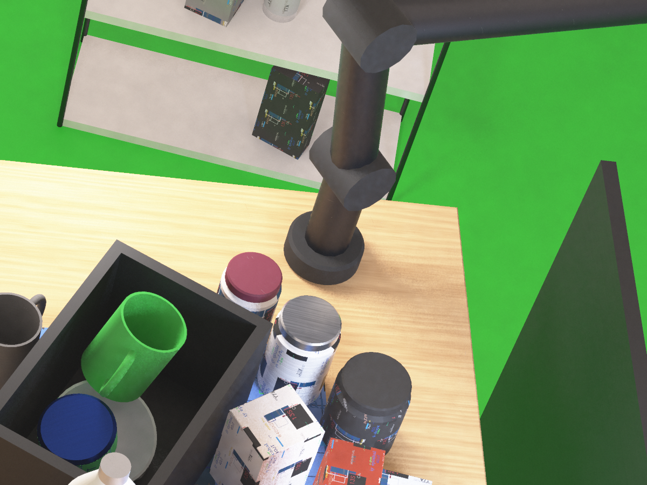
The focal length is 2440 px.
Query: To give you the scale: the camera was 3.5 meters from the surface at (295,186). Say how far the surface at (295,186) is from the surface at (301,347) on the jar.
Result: 1.17 meters
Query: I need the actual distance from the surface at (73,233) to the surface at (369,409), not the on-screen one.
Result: 0.39 meters
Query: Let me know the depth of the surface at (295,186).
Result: 3.5 meters
